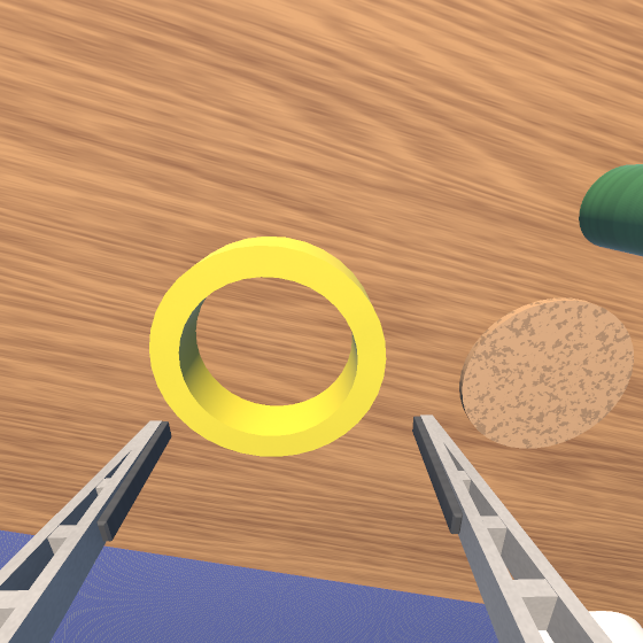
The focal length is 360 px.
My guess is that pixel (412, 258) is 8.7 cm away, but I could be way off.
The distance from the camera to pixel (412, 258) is 16.3 cm.
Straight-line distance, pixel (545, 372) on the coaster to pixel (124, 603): 178.3 cm.
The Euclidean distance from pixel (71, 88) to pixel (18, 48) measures 2 cm.
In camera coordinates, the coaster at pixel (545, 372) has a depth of 18.2 cm.
